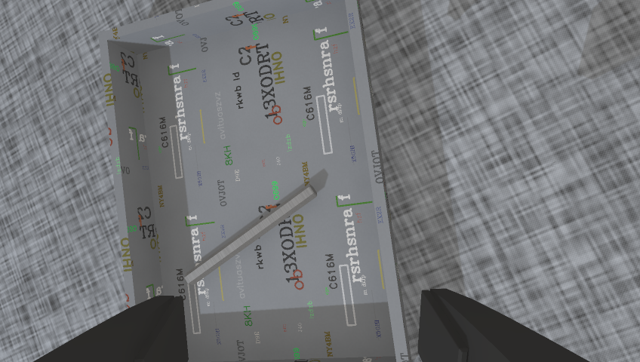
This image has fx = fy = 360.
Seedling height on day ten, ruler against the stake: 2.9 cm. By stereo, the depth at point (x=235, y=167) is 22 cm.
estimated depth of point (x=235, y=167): 22 cm
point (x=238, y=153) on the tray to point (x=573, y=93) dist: 18 cm
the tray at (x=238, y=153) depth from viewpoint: 22 cm
